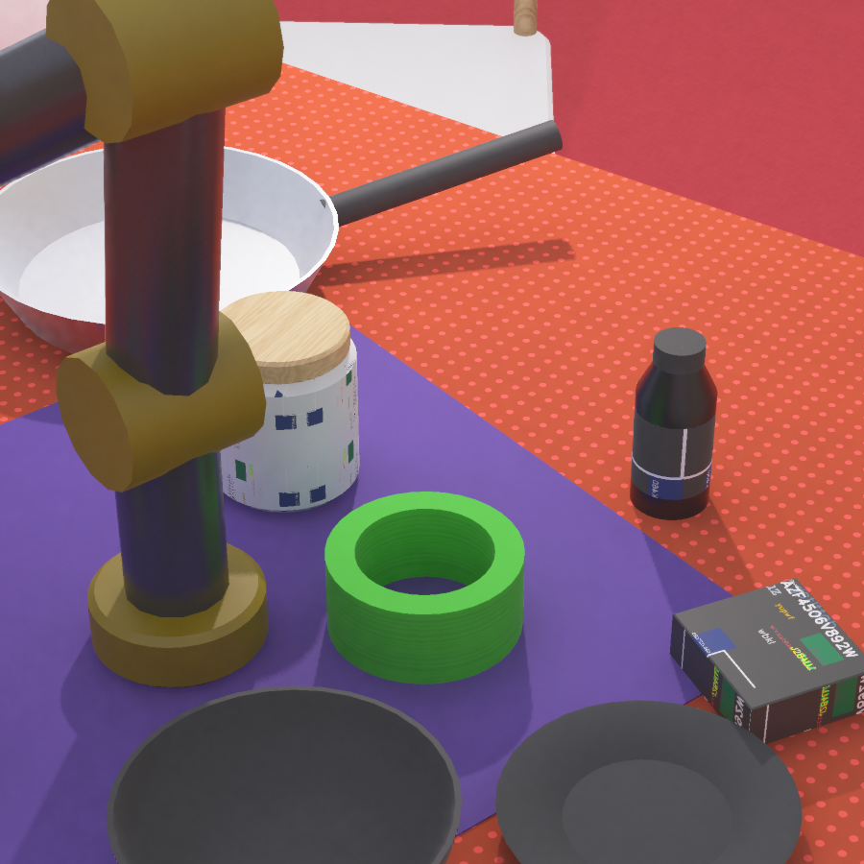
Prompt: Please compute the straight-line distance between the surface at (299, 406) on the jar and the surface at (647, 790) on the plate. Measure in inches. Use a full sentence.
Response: Going straight from the surface at (299, 406) on the jar to the surface at (647, 790) on the plate covers 12.1 inches.

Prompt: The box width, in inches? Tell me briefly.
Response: The true width of the box is 3.4 inches.

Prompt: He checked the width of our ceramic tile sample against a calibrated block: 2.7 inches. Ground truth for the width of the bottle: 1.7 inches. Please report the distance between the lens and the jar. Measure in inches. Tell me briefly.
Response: The jar is at a depth of 47.3 inches.

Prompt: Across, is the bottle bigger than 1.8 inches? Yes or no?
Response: no

